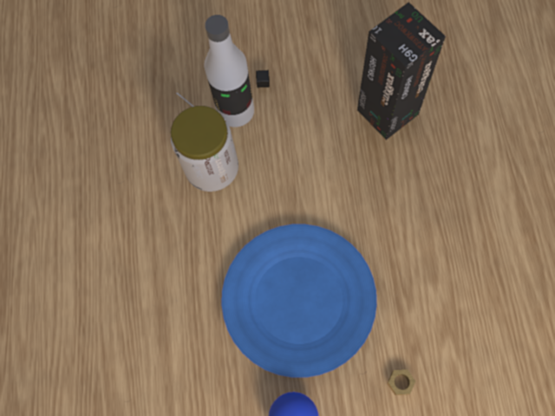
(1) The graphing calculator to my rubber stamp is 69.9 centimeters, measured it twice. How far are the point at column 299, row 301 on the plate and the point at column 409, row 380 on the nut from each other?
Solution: around 18.6 centimeters
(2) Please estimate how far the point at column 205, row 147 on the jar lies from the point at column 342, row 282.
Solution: around 27.5 centimeters
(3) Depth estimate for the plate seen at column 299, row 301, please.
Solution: around 93.2 centimeters
